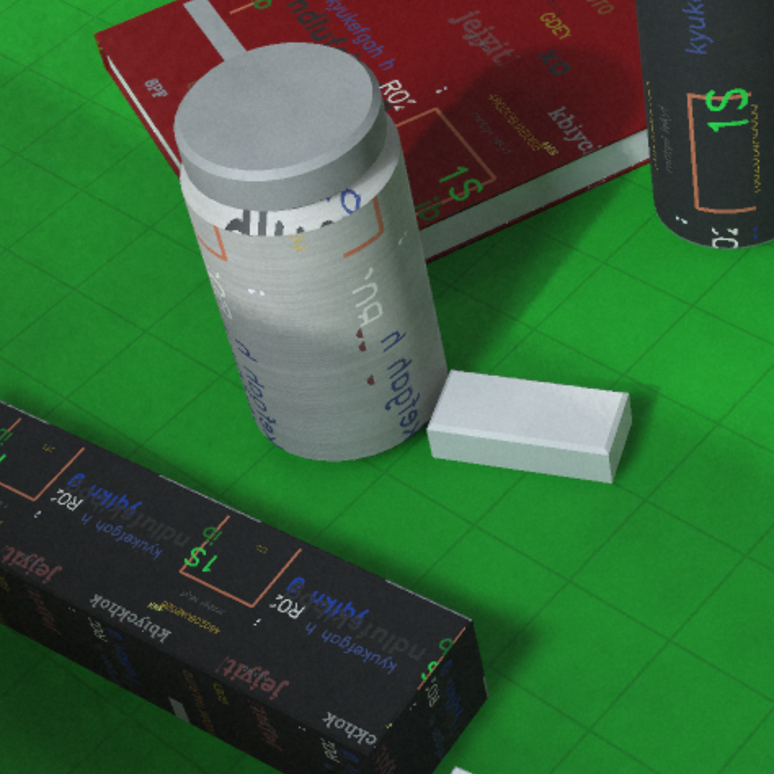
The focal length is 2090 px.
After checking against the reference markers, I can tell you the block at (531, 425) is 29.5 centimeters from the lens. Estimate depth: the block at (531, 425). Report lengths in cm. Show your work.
Depth: about 29.5 cm (given)
So the depth is 29.5 cm.
